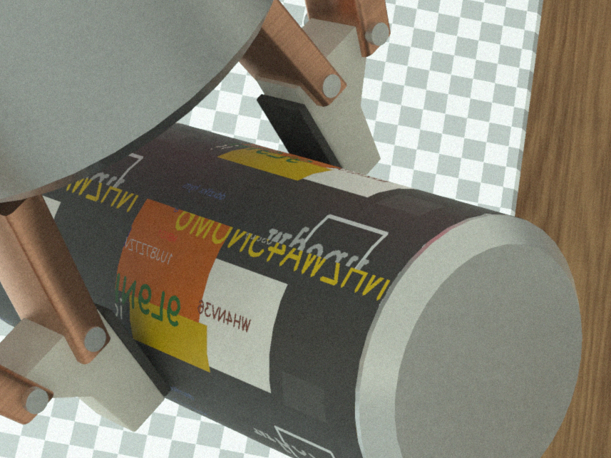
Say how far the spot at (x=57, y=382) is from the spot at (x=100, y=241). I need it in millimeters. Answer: around 34 millimetres
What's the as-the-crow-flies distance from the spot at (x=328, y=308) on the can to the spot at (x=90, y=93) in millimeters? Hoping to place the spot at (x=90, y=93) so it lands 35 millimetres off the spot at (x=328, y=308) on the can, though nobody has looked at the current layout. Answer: around 54 millimetres
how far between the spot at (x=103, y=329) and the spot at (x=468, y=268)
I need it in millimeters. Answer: around 69 millimetres
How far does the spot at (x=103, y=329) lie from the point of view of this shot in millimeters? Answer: around 315 millimetres
